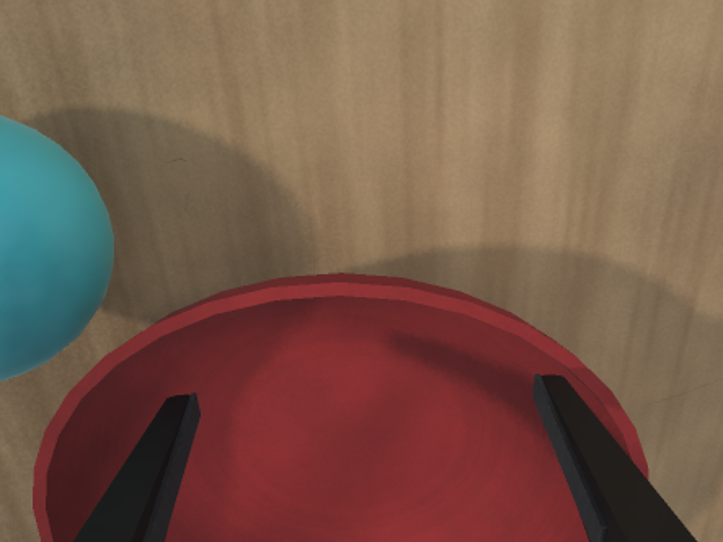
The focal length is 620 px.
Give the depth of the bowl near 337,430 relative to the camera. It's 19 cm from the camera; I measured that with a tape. The stated value is 19 cm.
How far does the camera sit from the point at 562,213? It's 15.9 cm away.
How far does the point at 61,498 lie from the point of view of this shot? Depth: 15.7 cm.
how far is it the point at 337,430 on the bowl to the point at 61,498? 7.6 cm
